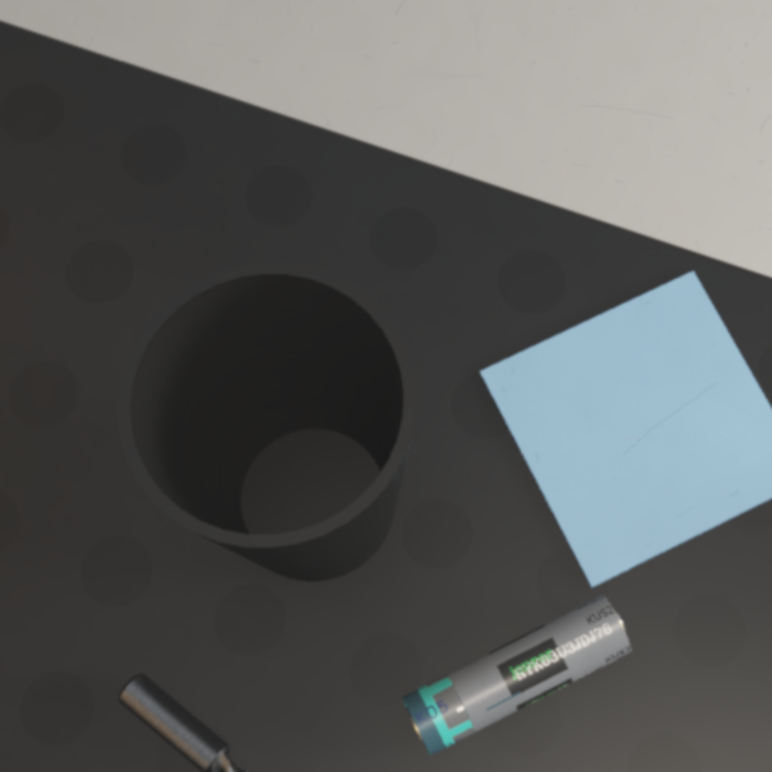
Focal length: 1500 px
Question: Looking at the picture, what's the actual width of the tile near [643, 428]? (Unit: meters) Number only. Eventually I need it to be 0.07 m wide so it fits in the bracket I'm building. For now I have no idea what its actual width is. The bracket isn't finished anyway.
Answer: 0.074

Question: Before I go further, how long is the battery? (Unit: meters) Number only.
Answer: 0.065

